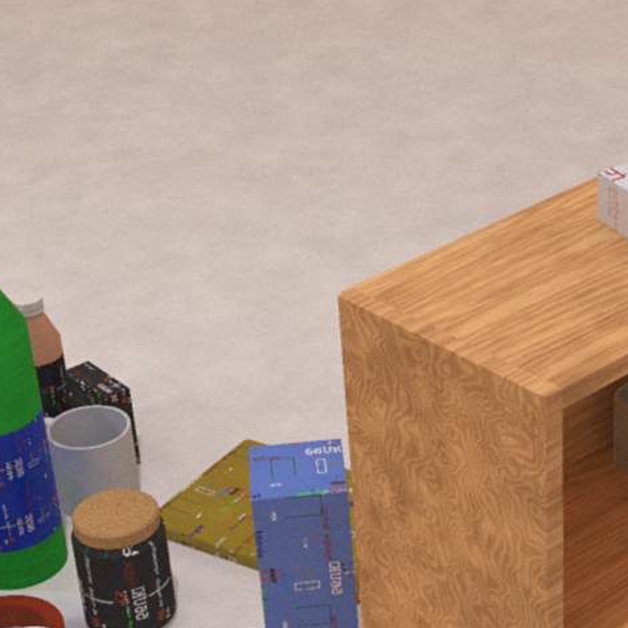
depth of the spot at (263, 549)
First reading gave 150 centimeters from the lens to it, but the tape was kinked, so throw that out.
136.9 centimeters

